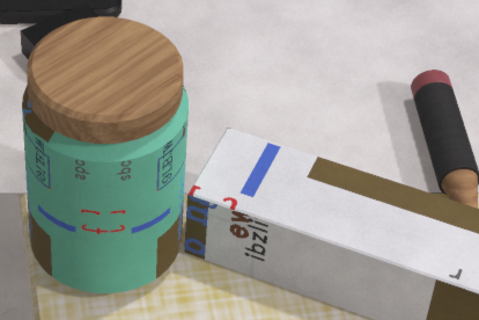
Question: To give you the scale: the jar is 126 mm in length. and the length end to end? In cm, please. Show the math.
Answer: Actual span ≈ 12.6 cm (given)
No estimate is needed, so the answer is 12.6 cm.
